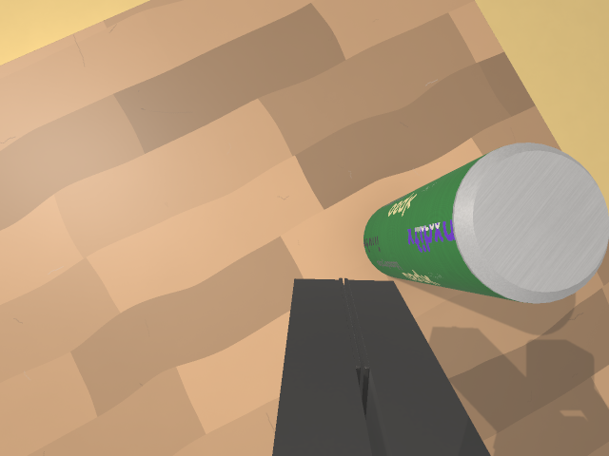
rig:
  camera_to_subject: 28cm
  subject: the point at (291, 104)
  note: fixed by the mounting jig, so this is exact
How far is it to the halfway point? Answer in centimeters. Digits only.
14
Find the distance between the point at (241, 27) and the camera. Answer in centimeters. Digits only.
28.3
